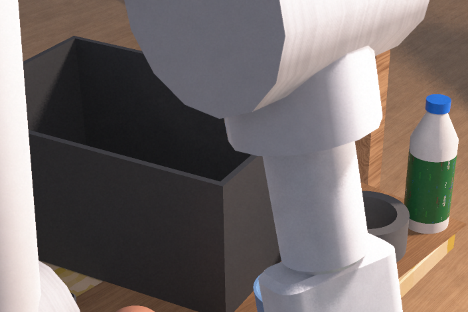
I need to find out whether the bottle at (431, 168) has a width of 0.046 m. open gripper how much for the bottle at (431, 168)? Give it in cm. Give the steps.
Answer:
Distance ≈ 120.0 cm
Opposite edges: (408, 161), (455, 166)
Apparent size = √((455 − 408)² + (166 − 161)²) = 47 px
Focal length ≈ 980 px
Physical size = distance × apparent size ÷ focal length = 120.0 × 47 ÷ 980 = 5.8 cm
